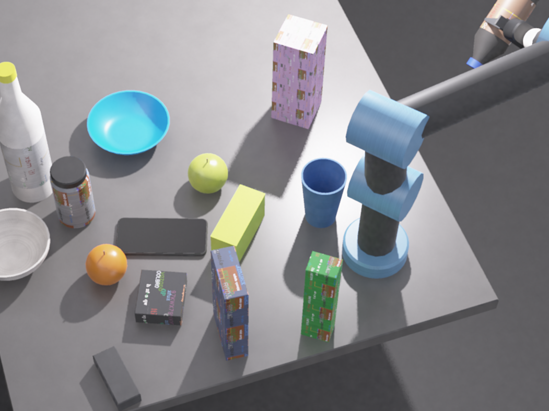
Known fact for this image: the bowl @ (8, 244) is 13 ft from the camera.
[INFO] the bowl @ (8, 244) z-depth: 13 ft
